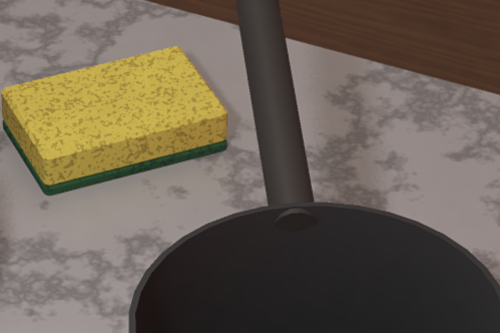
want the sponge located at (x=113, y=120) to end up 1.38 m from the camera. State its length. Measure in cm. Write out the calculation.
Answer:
Distance ≈ 144.3 cm
Edges: (13, 145), (214, 94)
Size in the image = √((214 − 13)² + (145 − 94)²) = 207 px
Focal length ≈ 2710 px
Physical size = distance × size in the image / focal length = 144.3 × 207 / 2710 = 11.0 cm
